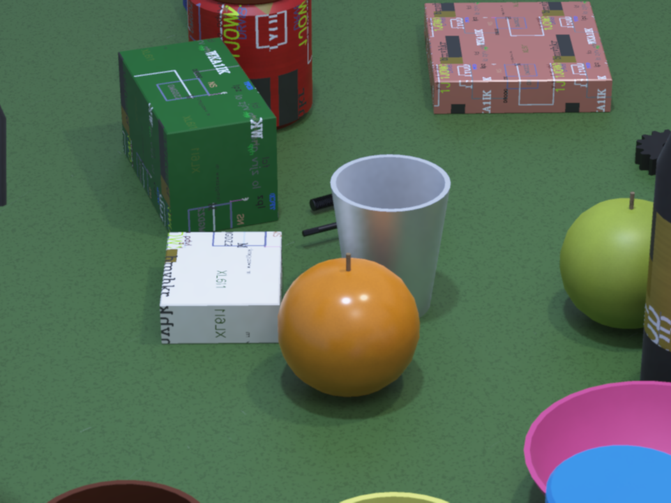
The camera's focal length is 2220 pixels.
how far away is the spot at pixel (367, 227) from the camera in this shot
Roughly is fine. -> 123 centimeters.
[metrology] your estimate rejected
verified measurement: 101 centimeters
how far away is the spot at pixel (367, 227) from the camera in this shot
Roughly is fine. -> 101 centimeters.
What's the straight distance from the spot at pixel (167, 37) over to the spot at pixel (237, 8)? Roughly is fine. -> 15 centimeters.
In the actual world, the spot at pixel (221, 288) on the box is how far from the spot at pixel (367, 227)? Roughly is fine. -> 8 centimeters.
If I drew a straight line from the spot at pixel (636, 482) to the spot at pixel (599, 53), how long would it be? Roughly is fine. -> 53 centimeters.
